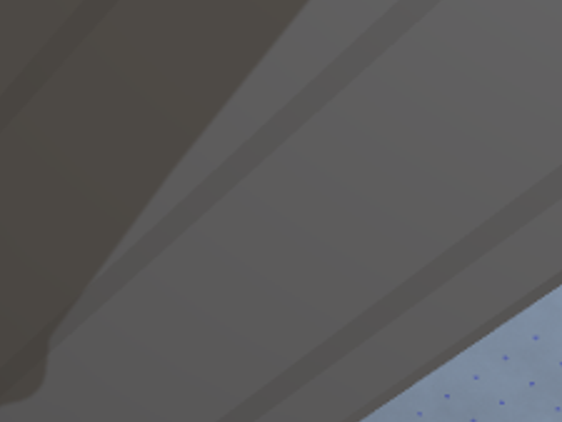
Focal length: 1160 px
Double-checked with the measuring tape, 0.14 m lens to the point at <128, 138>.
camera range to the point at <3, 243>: 0.15 m.
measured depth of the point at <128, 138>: 0.14 m.
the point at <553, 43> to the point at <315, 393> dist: 0.053 m.
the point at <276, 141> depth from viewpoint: 0.136 m.
